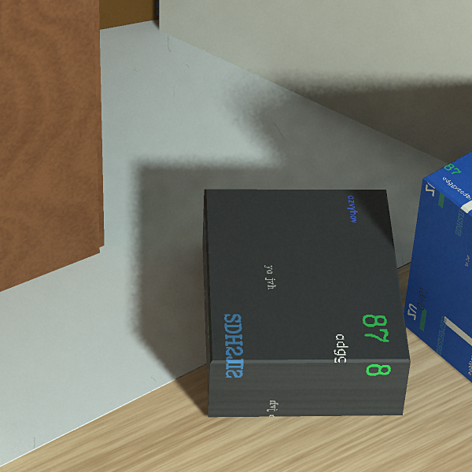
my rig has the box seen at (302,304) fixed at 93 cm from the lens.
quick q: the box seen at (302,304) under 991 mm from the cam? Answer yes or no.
Yes.

